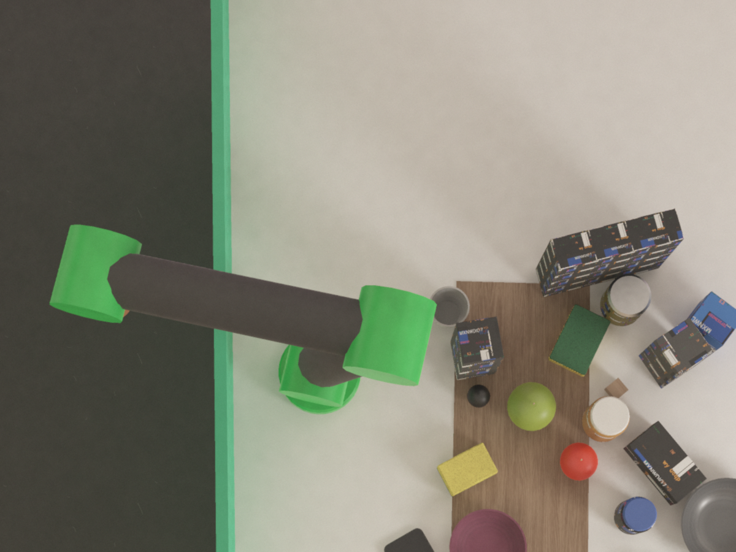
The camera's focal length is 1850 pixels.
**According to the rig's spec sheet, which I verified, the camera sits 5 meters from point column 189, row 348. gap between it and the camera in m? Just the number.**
5

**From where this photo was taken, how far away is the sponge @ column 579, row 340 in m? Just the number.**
3.8

